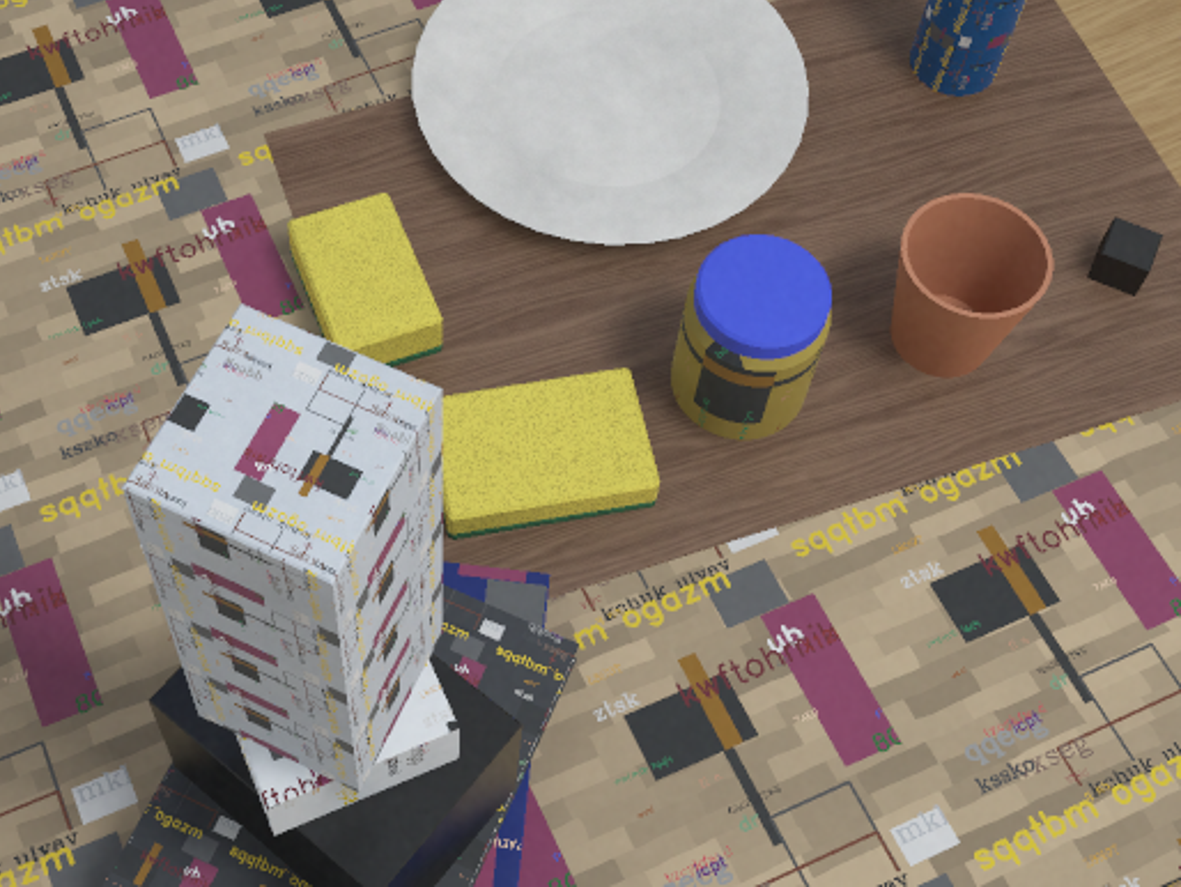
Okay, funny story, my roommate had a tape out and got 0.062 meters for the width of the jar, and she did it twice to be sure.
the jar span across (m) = 0.062
